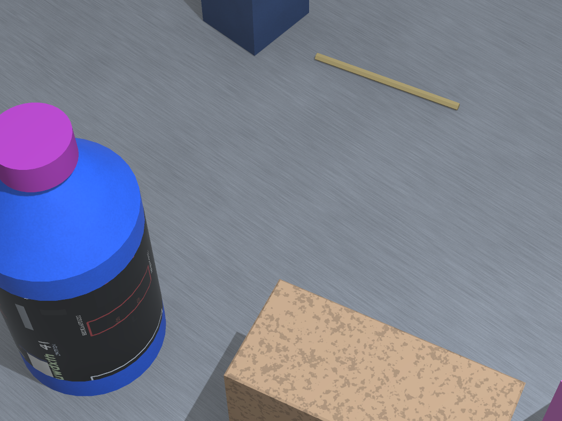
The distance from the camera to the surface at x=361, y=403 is 38.4 cm.
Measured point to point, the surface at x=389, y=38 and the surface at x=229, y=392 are 25.8 cm apart.
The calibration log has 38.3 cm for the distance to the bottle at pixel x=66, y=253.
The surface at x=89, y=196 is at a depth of 38.4 cm.
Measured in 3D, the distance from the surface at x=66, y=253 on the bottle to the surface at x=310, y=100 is 21.3 cm.
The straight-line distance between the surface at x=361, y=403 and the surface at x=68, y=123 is 14.4 cm.
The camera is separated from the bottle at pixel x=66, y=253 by 38.3 cm.
